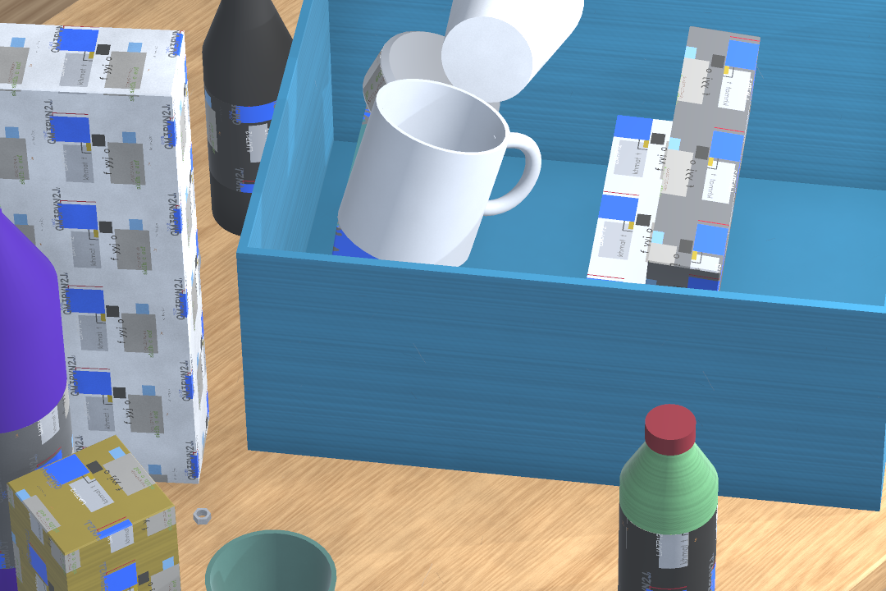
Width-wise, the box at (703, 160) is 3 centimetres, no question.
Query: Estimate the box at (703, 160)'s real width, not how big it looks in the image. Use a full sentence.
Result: The box at (703, 160) measures 3 centimetres across.
